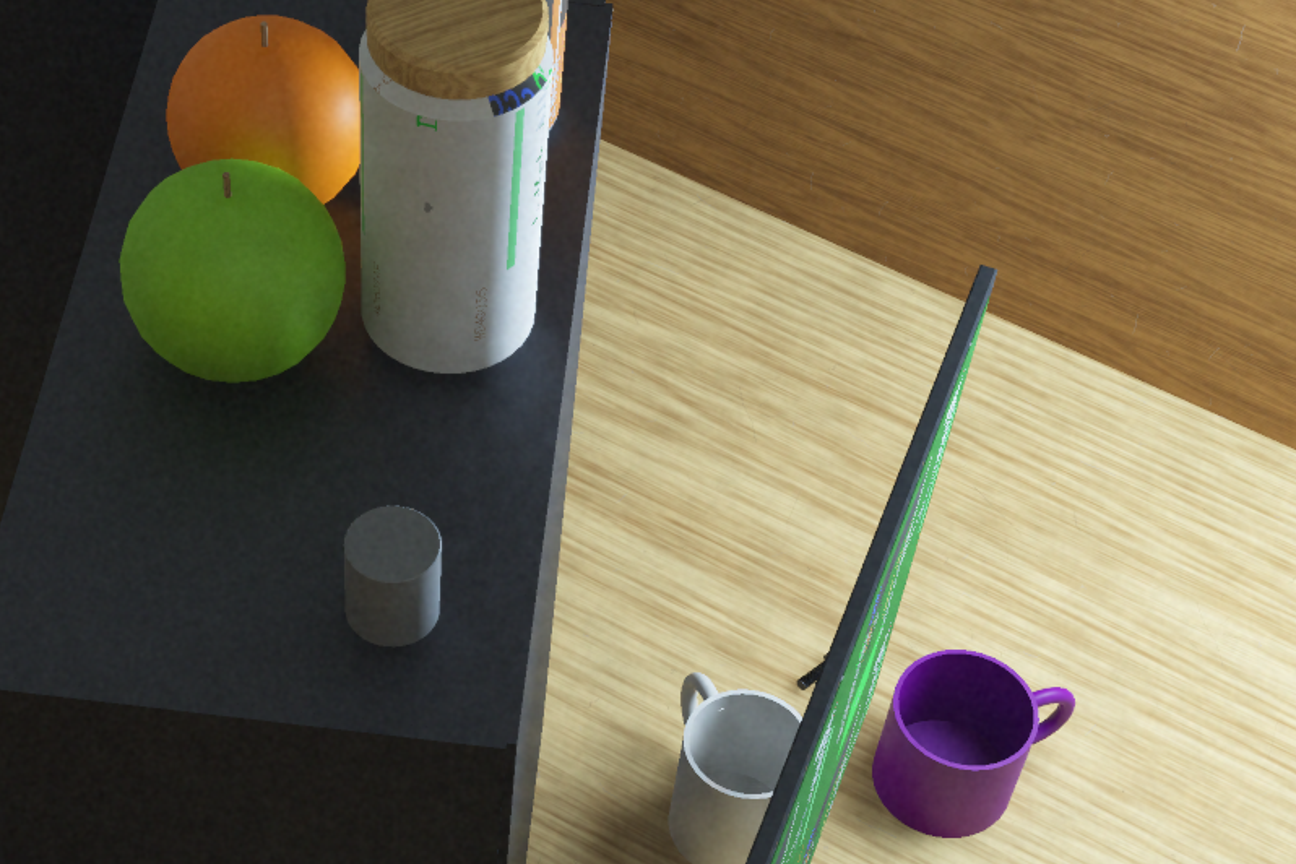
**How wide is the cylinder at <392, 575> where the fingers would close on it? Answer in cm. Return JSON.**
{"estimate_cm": 3.1}

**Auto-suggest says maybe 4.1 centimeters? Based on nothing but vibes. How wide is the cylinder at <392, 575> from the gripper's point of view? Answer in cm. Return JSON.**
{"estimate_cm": 3.1}

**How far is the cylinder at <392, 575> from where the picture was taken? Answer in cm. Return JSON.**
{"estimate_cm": 80.2}

